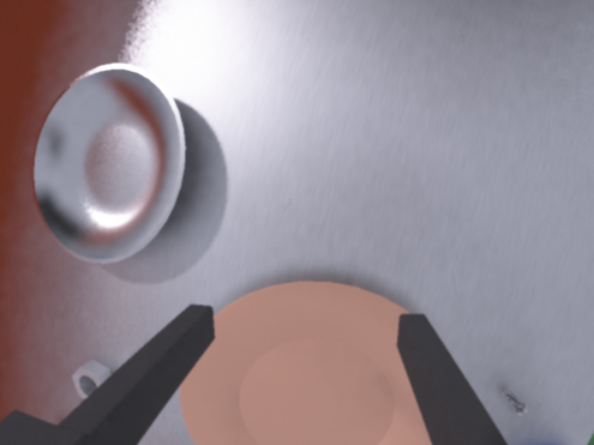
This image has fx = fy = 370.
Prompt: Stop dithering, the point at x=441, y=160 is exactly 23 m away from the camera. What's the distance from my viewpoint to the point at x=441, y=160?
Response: About 23.1 centimetres, going by the photo. Is 23 m a typo?

